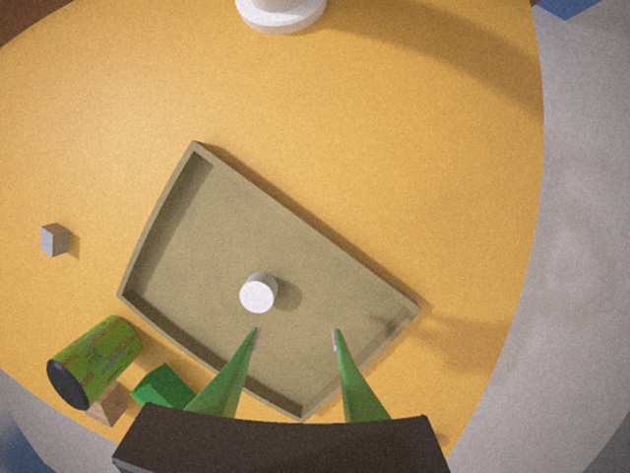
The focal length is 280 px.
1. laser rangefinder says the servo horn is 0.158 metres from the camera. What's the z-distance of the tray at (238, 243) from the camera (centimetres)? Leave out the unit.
26.2
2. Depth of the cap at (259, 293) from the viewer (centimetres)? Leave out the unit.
24.3
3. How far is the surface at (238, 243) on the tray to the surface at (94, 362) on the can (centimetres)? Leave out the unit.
20.6
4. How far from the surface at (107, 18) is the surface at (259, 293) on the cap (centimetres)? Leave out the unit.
39.8
